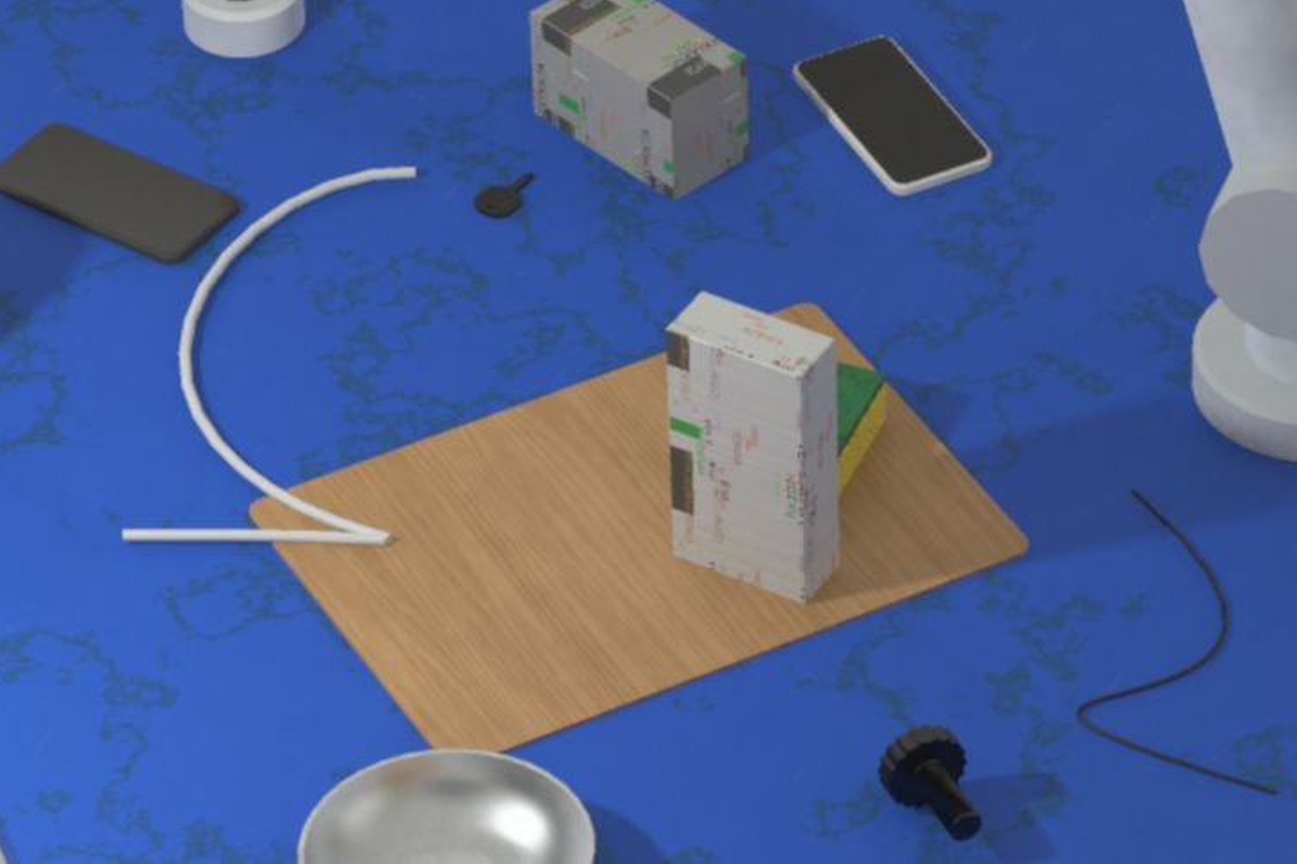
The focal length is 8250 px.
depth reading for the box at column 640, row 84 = 4.89 m
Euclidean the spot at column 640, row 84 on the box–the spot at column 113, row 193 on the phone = 0.32 m
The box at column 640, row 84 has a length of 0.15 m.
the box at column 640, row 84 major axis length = 0.15 m
